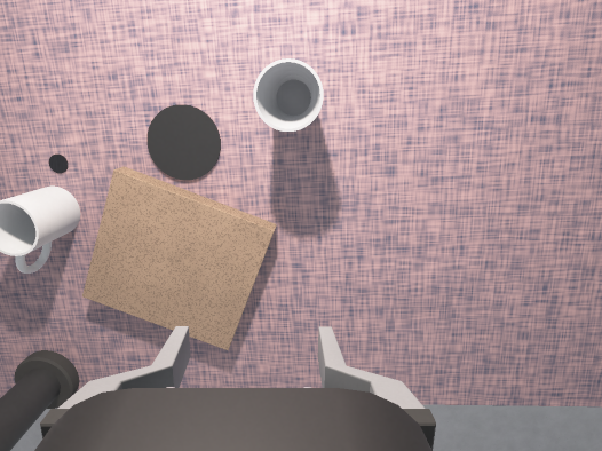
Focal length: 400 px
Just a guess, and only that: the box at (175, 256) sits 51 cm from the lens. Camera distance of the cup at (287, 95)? The range from the camera to the cup at (287, 95) is 46.6 cm.
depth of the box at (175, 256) The camera is separated from the box at (175, 256) by 50.5 cm.
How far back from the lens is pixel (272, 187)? Along the camera's viewing axis, pixel (272, 187) is 50.3 cm out.
